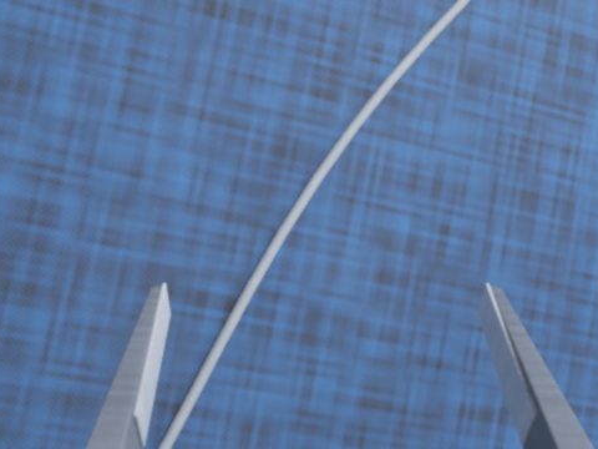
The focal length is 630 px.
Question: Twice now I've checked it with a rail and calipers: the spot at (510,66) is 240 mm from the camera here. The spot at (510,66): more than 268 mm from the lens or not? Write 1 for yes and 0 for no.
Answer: 0

